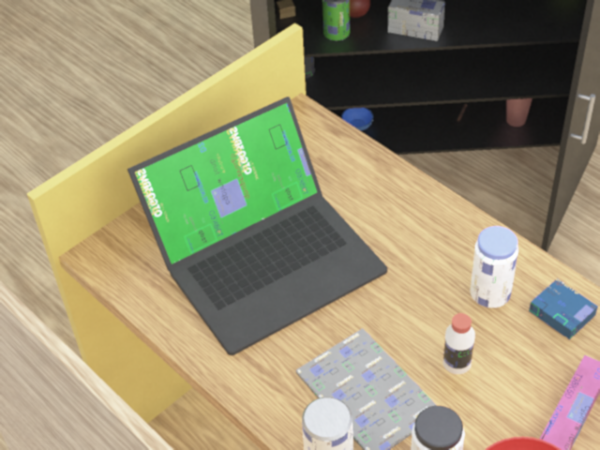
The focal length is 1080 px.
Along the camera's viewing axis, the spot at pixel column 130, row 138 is 1.92 m out.
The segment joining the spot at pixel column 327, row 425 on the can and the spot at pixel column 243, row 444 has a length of 0.9 m.
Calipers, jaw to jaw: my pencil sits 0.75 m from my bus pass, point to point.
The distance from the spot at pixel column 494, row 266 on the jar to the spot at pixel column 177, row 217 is 0.55 m.
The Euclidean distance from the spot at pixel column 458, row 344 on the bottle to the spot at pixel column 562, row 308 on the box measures 0.22 m.
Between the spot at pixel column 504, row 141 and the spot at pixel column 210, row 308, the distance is 1.44 m.
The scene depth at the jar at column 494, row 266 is 1.74 m.
